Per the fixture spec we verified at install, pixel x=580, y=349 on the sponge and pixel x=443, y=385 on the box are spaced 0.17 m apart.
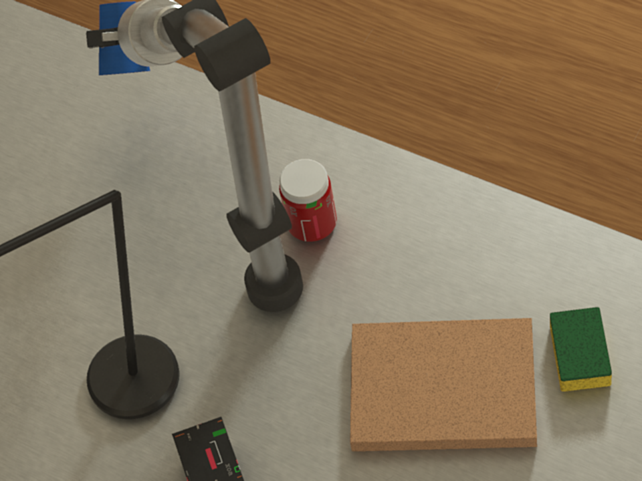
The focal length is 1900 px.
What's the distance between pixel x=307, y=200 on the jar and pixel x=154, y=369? ~0.28 m
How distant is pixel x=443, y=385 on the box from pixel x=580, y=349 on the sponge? 0.17 m
